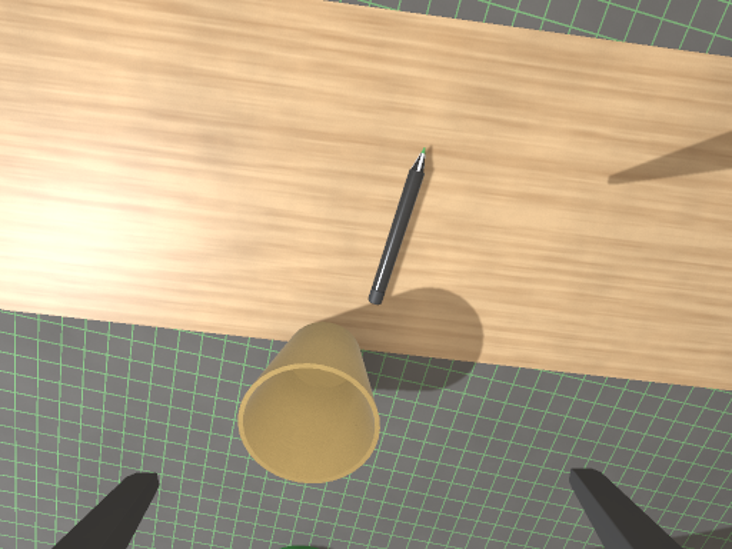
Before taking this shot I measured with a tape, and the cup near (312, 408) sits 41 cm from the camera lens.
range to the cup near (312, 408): 41 cm.
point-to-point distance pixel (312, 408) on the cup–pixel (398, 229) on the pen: 19.8 cm.
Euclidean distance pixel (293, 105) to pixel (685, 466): 58.8 cm.
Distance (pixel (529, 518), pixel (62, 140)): 64.9 cm.
